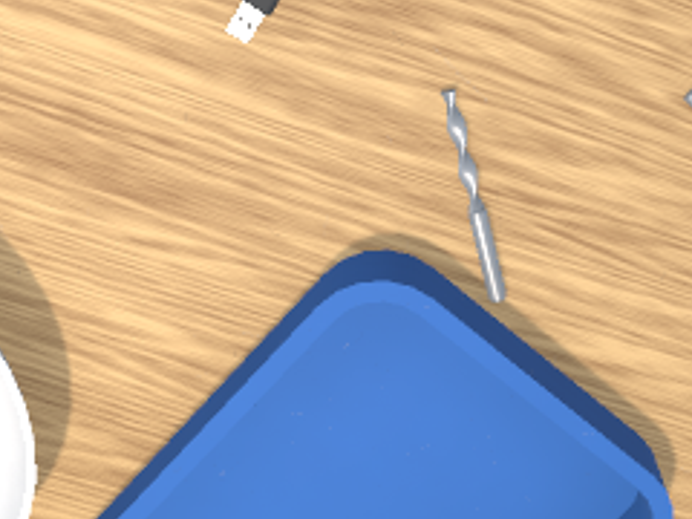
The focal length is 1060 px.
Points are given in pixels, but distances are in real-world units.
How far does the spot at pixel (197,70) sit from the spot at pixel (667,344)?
approx. 7.9 inches
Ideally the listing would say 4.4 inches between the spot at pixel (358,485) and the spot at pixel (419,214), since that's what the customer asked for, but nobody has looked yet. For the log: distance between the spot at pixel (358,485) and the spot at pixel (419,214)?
approx. 4.7 inches
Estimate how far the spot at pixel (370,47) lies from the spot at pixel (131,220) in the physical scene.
approx. 4.3 inches
